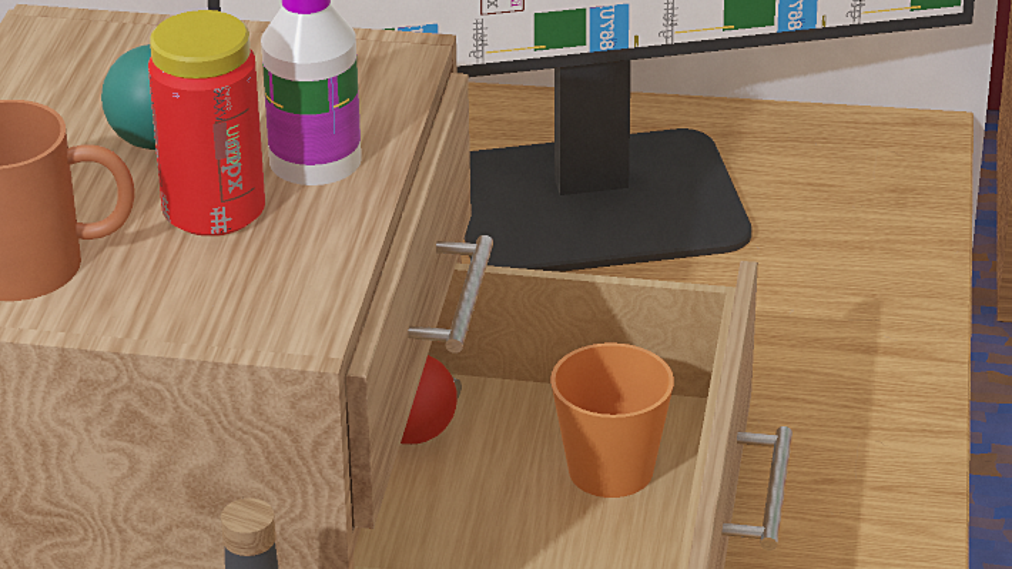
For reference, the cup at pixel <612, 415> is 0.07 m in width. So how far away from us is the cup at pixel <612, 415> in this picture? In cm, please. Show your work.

Actual span ≈ 7.0 cm (as stated)
Edge pixels: (560, 430), (668, 408)
Apparent span = sqrt((668 - 560)^2 + (430 - 408)^2) = 110 px
Focal length ≈ 2860 px
Depth = focal length * actual span / apparent span = 2860 * 7.0 / 110 = 182.0 cm
